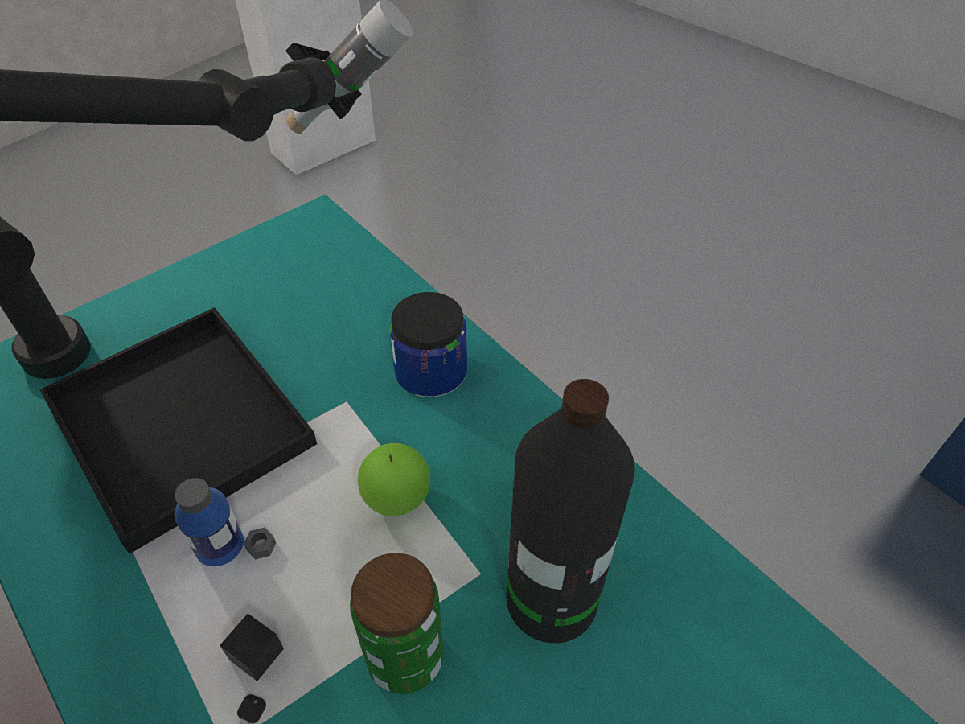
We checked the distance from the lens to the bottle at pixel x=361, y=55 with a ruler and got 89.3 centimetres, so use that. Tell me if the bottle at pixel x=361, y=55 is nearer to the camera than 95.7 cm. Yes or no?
Yes.
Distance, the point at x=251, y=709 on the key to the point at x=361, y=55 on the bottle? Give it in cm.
69.6
